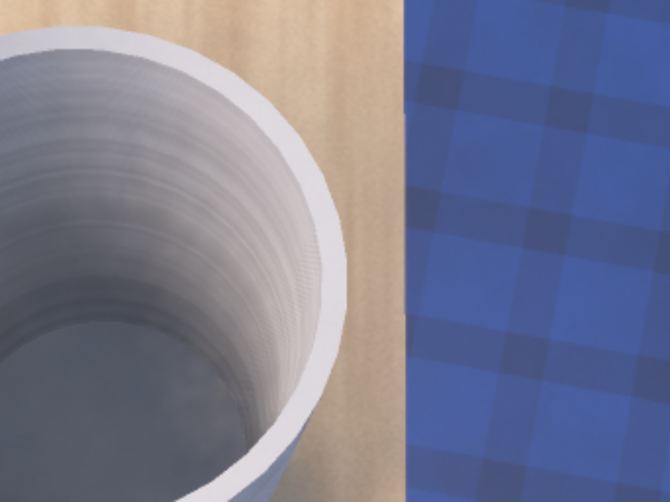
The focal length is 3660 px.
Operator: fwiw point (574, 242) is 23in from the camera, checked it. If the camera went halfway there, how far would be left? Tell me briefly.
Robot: Going by the figure you gave, it's 11.5in.
